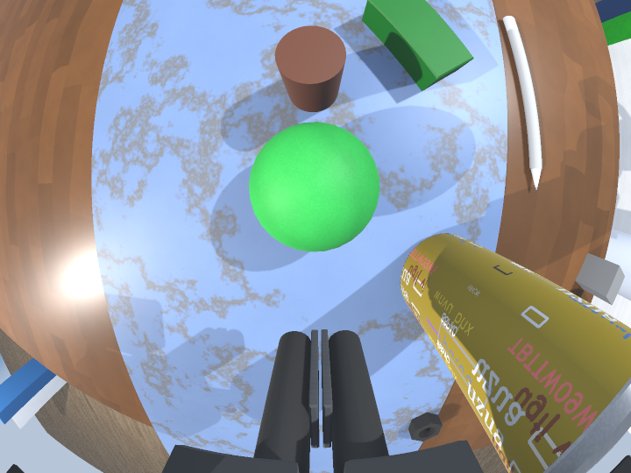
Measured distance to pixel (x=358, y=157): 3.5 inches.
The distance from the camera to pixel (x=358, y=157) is 3.5 inches.
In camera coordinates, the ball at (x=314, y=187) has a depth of 3.3 inches.
